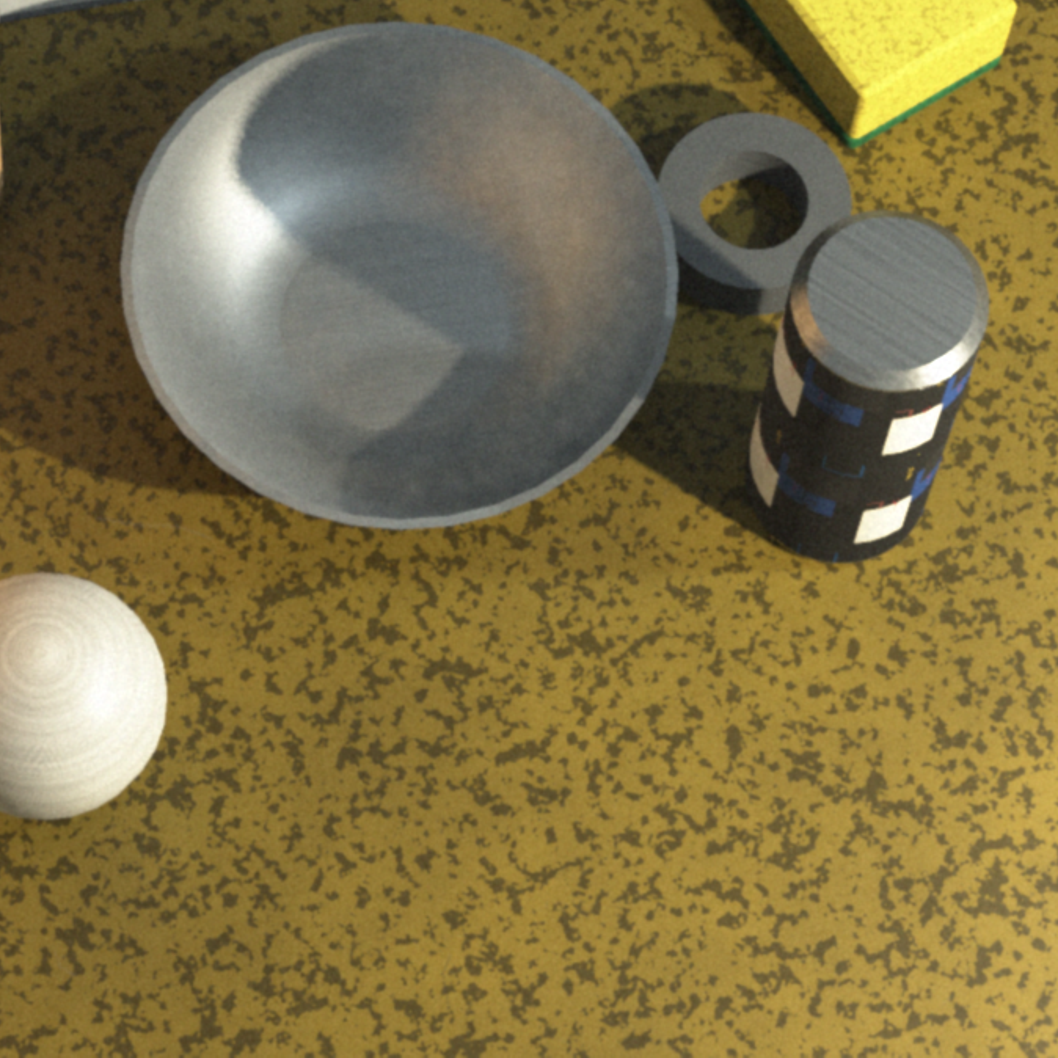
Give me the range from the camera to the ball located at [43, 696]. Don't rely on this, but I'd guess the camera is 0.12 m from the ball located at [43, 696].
Roughly 1.45 m
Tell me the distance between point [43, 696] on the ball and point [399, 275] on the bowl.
Roughly 0.19 m
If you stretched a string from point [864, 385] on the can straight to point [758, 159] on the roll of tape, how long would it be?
Roughly 0.17 m
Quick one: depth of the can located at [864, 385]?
Roughly 1.42 m
